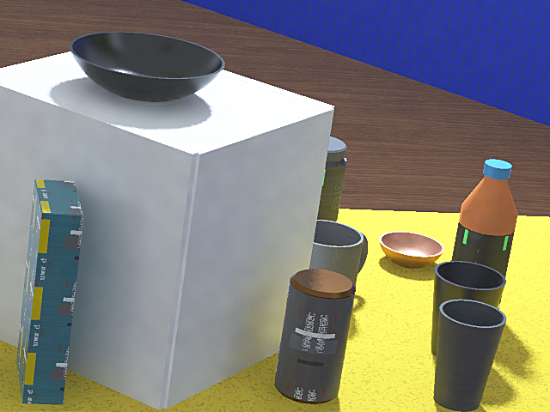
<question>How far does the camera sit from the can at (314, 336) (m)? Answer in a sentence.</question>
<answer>I'd estimate 1.86 m.</answer>
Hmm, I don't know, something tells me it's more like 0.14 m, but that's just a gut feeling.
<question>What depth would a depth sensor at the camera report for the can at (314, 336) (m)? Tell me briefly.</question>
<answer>1.86 m or so.</answer>
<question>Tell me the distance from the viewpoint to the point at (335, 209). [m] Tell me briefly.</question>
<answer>Depth: 2.35 m.</answer>
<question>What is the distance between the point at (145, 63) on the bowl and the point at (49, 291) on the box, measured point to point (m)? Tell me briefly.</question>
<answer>Roughly 0.3 m in a straight line.</answer>
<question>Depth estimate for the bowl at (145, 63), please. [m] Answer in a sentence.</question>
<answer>It's roughly 1.95 m from the lens.</answer>
